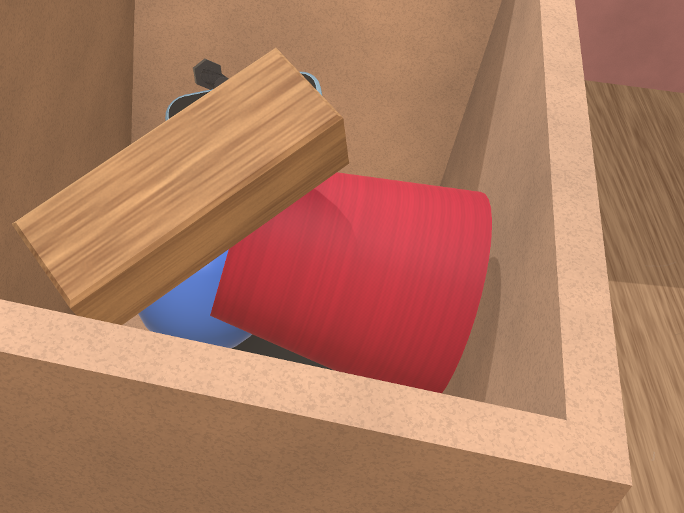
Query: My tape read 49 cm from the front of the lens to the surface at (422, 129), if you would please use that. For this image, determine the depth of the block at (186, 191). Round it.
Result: The camera sees the block at (186, 191) at a depth of 27 cm.
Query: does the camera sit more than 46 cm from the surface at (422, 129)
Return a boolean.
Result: true
